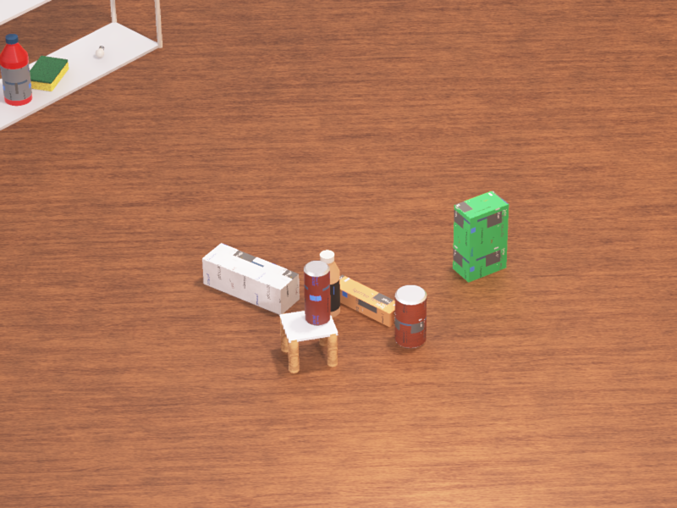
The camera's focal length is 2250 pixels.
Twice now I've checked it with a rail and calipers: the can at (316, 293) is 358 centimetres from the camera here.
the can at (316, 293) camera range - 358 centimetres
